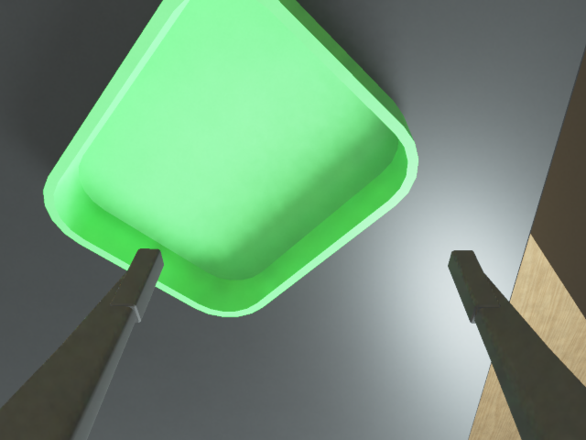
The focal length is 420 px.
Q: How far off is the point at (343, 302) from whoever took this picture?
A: 35 cm
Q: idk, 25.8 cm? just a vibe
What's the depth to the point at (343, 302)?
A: 35 cm
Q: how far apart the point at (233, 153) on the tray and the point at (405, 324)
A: 21.3 cm
